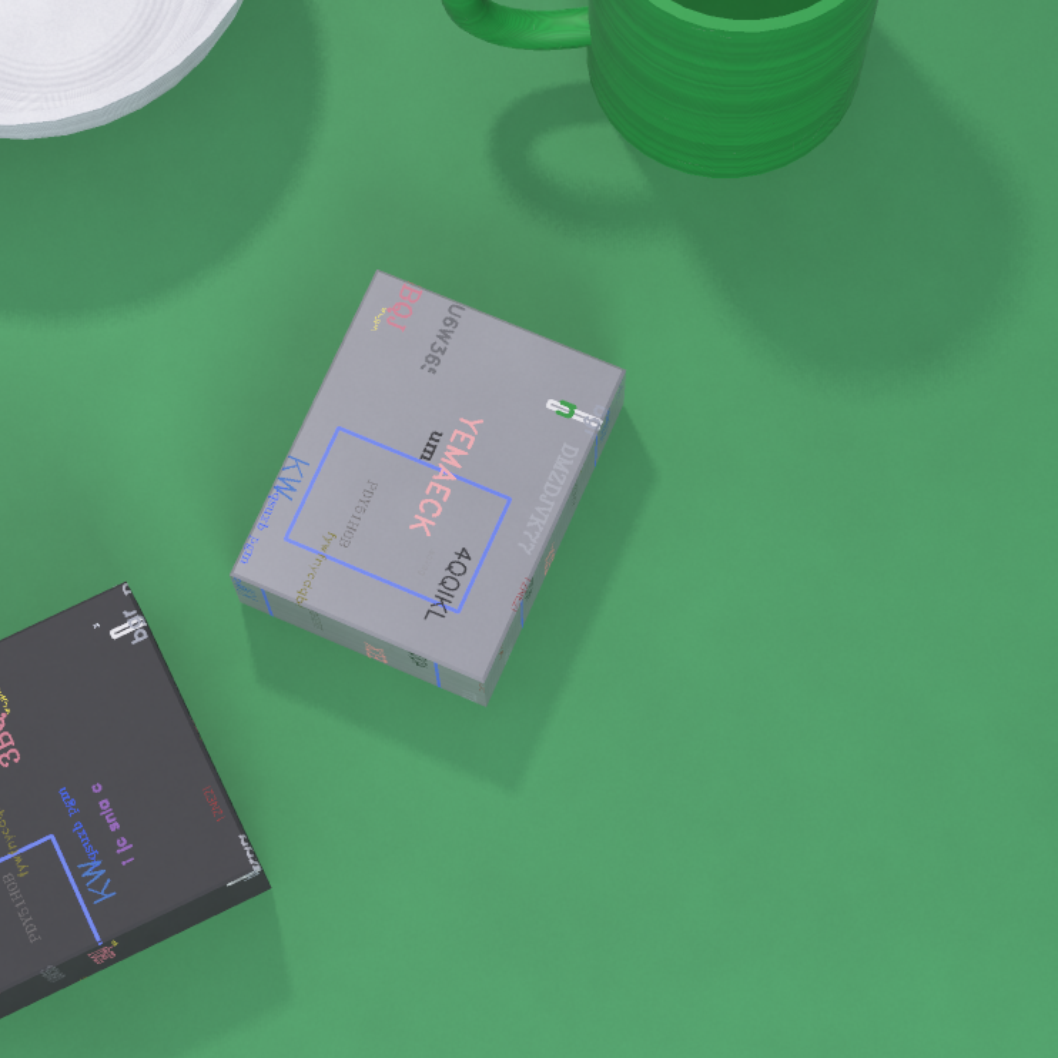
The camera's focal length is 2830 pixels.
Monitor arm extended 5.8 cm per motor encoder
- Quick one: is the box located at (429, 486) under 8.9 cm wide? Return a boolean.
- True
